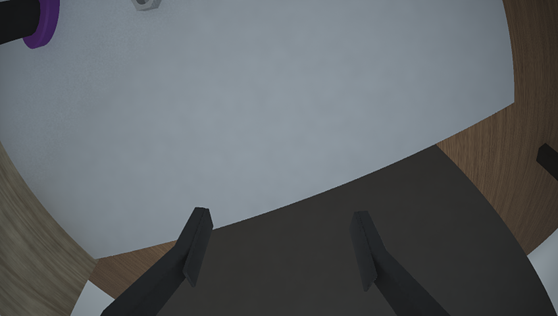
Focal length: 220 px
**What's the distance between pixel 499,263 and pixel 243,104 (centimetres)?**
46.9

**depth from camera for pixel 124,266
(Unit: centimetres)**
183.5

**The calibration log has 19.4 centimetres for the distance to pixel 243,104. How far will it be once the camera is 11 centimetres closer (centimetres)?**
8.4

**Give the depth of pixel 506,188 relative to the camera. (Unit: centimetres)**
109.5

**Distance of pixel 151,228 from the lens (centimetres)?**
29.9

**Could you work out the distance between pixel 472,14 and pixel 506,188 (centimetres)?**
192.8

